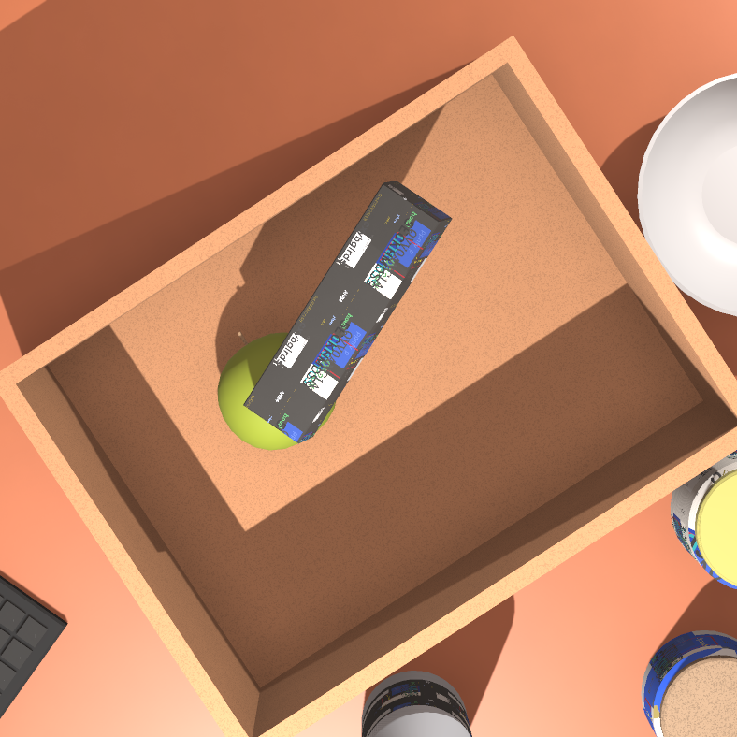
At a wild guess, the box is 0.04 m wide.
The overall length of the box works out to 0.18 m.
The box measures 0.05 m across.
